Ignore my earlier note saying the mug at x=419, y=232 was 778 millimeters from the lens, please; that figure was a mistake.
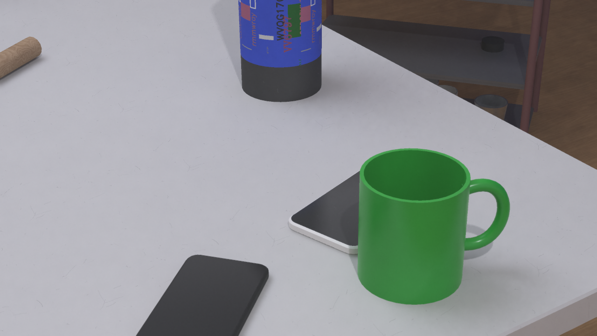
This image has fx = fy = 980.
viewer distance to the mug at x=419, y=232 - 706 millimeters
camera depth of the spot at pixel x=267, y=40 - 1017 millimeters
